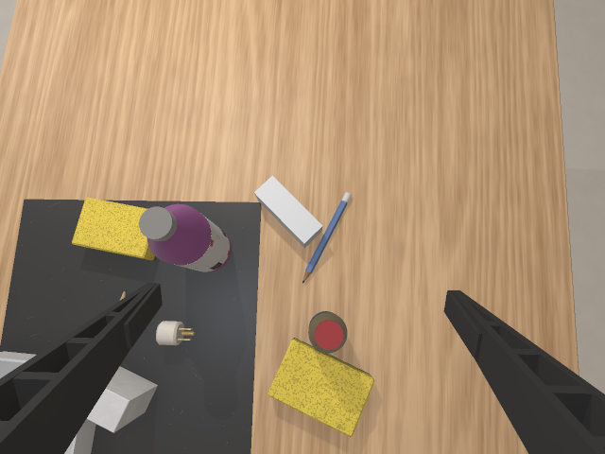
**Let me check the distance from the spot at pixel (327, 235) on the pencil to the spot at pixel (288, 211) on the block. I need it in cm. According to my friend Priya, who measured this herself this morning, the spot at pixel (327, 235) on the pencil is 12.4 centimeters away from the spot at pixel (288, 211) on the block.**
12.4 centimeters

